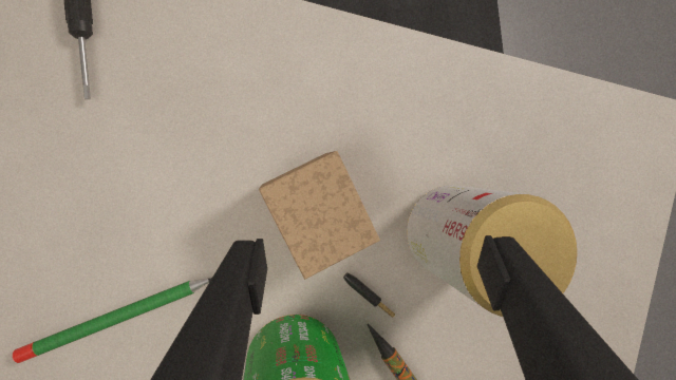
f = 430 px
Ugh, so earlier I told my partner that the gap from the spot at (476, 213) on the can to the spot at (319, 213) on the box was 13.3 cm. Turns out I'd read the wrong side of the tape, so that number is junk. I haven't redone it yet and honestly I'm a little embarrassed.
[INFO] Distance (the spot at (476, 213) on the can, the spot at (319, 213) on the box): 9.5 cm
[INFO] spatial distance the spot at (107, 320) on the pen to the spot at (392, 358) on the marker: 21.7 cm
